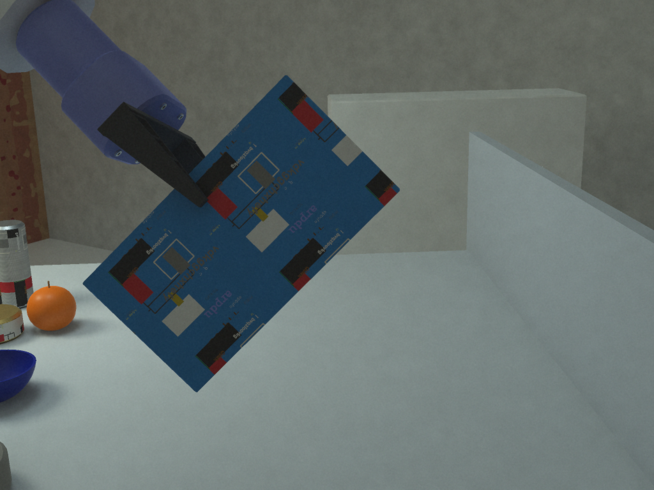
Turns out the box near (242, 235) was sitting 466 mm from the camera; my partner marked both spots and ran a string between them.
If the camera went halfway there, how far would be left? It works out to 233 mm.
